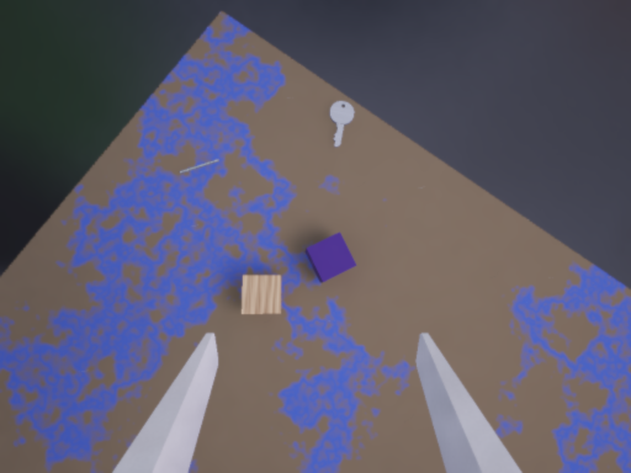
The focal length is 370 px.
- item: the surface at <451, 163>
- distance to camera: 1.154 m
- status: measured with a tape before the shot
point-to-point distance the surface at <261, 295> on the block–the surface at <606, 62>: 1.501 m
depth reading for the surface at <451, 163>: 1.154 m
